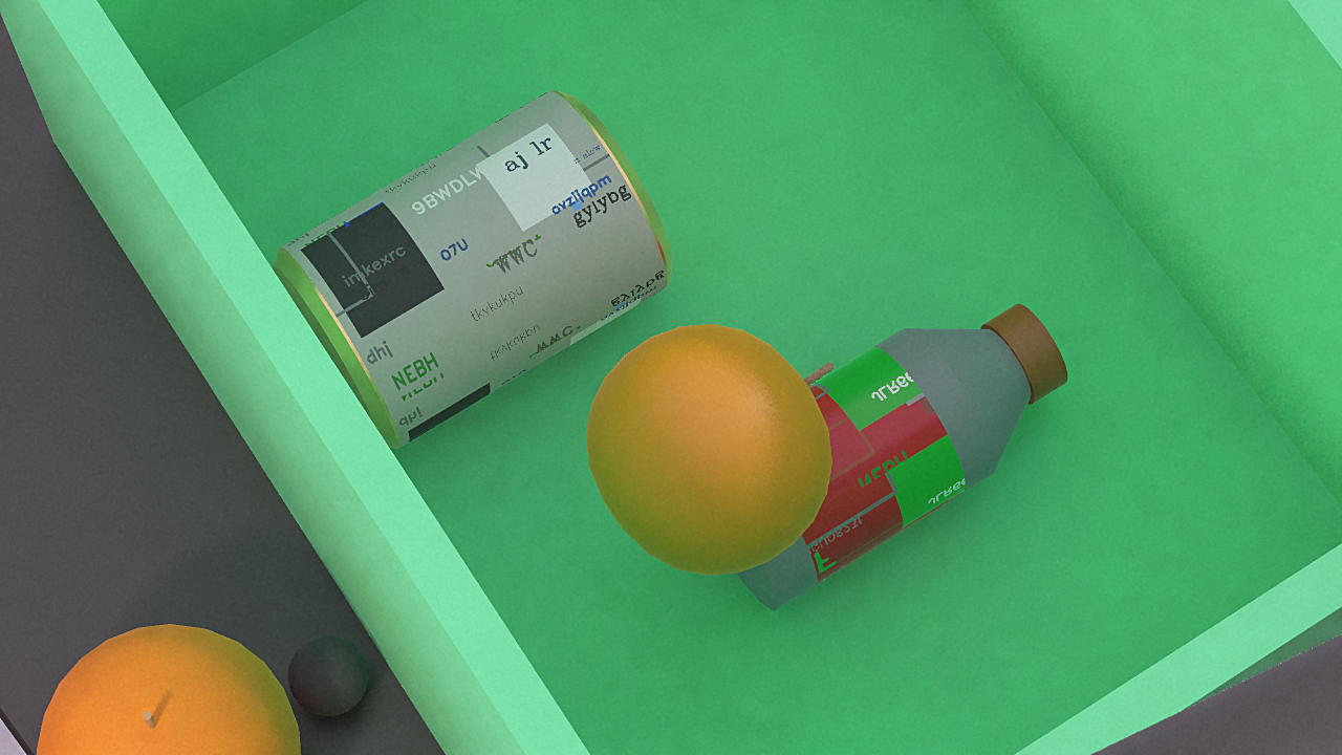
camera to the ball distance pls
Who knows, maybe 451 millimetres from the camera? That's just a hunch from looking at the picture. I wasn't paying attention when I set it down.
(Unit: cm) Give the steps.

Physical size ≈ 2.5 cm
Edge pixels: (292, 658), (363, 693)
Size in the image = sqrt((363 - 292)^2 + (693 - 658)^2) = 79 px
Focal length ≈ 3470 px
Depth = focal length * physical size / size in the image = 3470 * 2.5 / 79 = 109.8 cm
